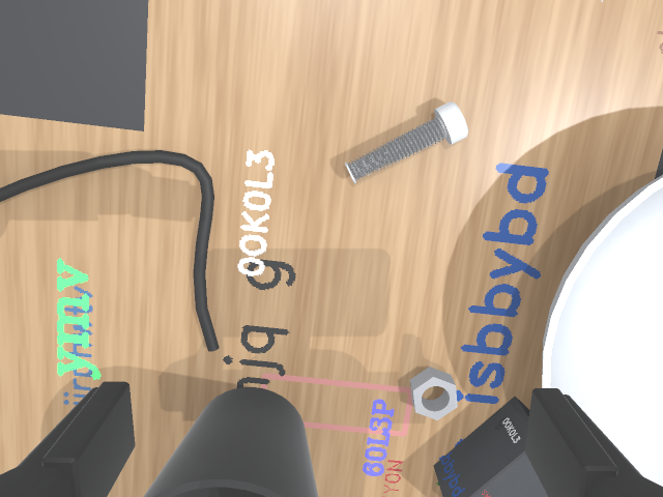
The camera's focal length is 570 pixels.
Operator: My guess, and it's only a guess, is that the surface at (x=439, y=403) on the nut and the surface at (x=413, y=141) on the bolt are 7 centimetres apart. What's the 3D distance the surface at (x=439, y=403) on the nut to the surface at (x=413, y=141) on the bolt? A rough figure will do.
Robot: A string stretched from the surface at (x=439, y=403) on the nut to the surface at (x=413, y=141) on the bolt would measure 12 centimetres.
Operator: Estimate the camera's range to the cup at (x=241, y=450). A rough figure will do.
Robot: The camera depth at the cup at (x=241, y=450) is 20 centimetres.
